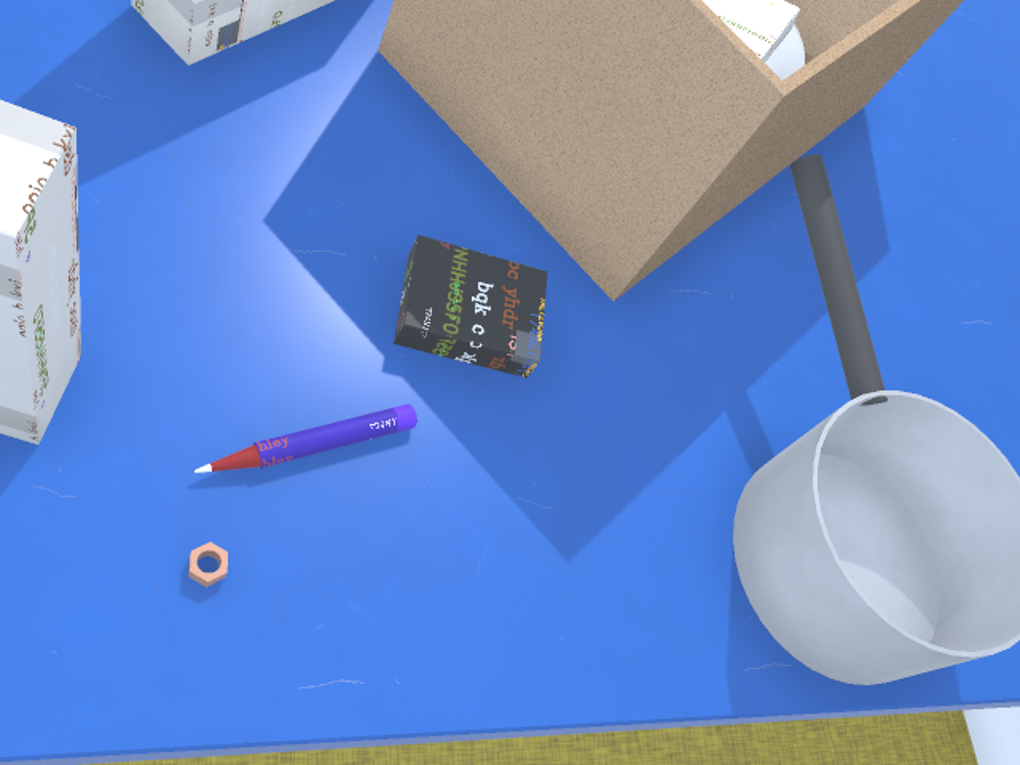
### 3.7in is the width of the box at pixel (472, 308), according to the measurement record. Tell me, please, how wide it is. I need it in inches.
3.7in

